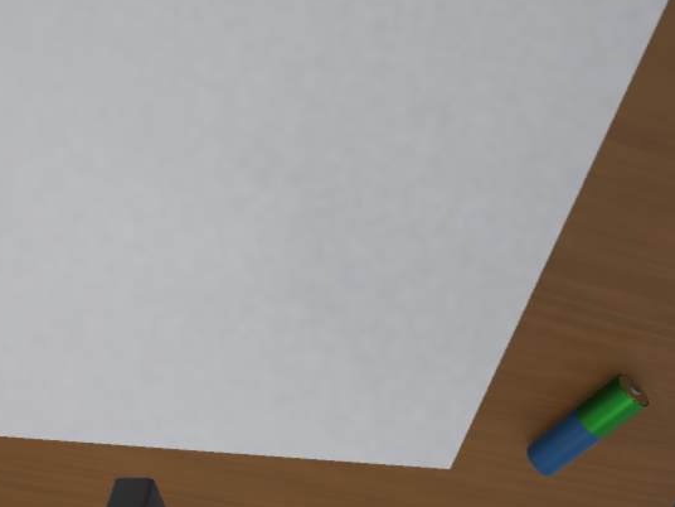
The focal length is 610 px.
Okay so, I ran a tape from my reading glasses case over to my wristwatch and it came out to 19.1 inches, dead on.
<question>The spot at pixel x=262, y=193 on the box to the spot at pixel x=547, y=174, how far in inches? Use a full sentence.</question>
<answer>The segment joining the spot at pixel x=262, y=193 on the box and the spot at pixel x=547, y=174 has a length of 2.9 inches.</answer>
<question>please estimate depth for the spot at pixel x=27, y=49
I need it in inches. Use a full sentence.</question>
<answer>The distance from the camera to the spot at pixel x=27, y=49 is 5.5 inches.</answer>
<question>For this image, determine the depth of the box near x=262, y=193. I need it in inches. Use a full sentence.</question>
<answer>The depth at the box near x=262, y=193 is 6.4 inches.</answer>
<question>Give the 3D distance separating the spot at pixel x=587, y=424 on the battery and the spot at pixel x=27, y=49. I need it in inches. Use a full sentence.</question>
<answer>The vector from the spot at pixel x=587, y=424 on the battery to the spot at pixel x=27, y=49 has a length of 10.8 inches.</answer>
